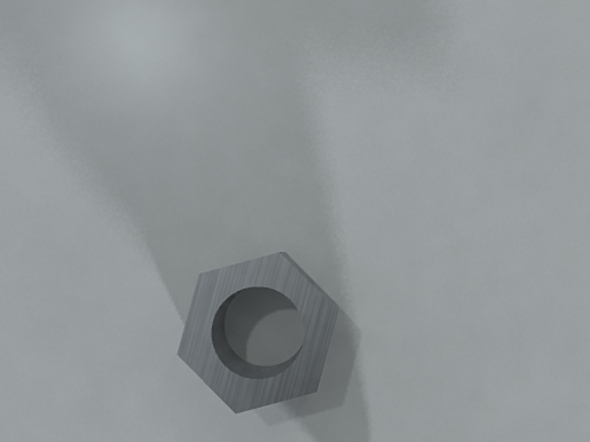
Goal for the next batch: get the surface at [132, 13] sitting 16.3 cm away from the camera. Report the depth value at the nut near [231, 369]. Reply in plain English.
The depth is 12.2 cm.
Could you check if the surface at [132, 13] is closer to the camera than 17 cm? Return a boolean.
True
